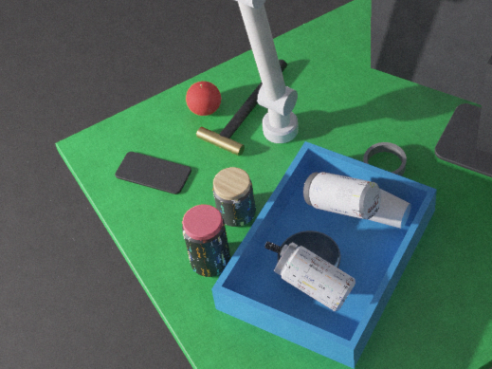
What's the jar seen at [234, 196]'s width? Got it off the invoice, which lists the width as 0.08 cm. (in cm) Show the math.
0.08 cm can't be right, so I'll go by the picture.
Distance ≈ 212.3 cm
Endpoints: (215, 200), (254, 193)
Apparent size = √((254 - 215)² + (200 - 193)²) = 40 px
Focal length ≈ 1040 px
Actual size = distance · apparent size / focal length = 212.3 · 40 / 1040 = 8.2 cm
